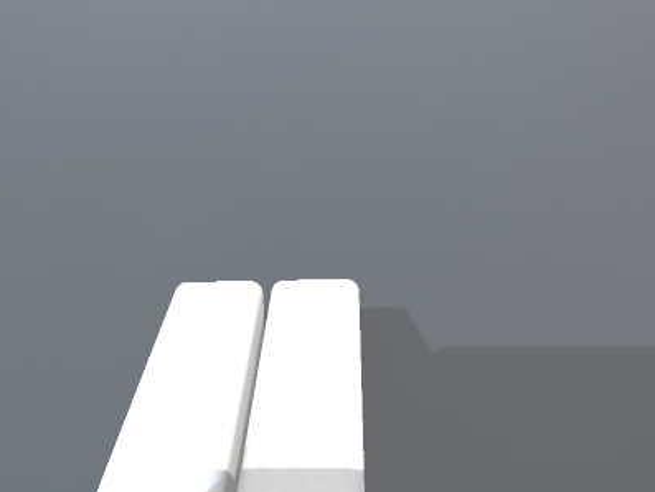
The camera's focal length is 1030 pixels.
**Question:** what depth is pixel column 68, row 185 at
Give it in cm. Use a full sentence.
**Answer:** Pixel column 68, row 185 is at a depth of 12.9 centimeters.

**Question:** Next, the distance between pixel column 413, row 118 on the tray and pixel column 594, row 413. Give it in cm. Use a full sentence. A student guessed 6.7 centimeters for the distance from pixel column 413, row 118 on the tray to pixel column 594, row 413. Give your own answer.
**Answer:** Pixel column 413, row 118 on the tray and pixel column 594, row 413 are 4.7 centimeters apart.

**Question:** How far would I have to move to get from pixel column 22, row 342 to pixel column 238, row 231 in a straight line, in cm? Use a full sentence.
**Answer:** The distance from pixel column 22, row 342 to pixel column 238, row 231 is 3.2 centimeters.

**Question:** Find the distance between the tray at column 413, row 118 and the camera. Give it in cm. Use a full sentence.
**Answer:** The distance from the camera to the tray at column 413, row 118 is 12.6 centimeters.

